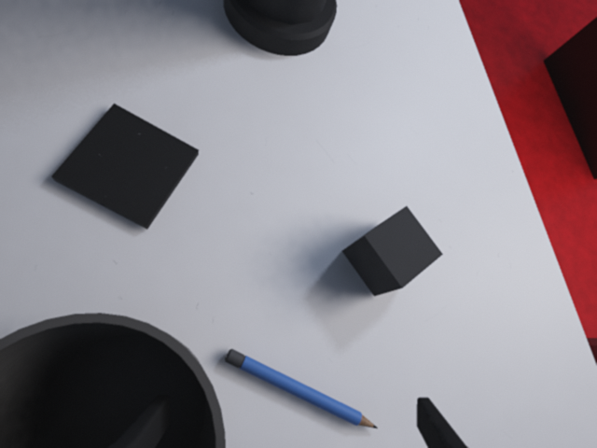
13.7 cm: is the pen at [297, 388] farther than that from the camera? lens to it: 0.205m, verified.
Yep
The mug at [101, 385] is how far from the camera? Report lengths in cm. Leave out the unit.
18.6
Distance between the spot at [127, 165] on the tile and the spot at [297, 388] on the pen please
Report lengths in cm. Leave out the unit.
15.8
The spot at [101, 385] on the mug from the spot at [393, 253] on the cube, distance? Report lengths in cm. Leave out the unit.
16.5
